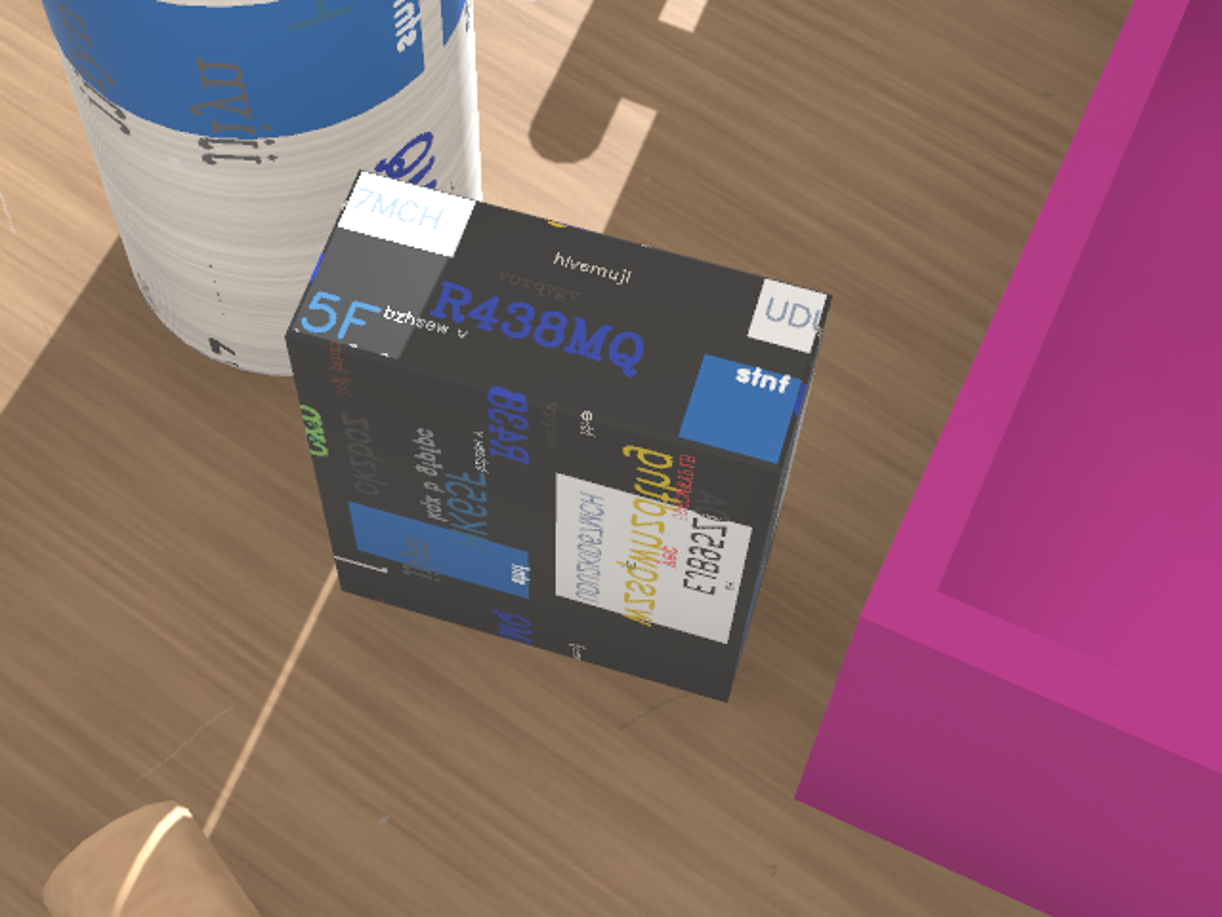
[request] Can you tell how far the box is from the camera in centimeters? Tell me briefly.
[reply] 25.9 centimetres or so.
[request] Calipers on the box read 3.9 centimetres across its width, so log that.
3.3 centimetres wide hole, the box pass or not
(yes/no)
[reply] No.
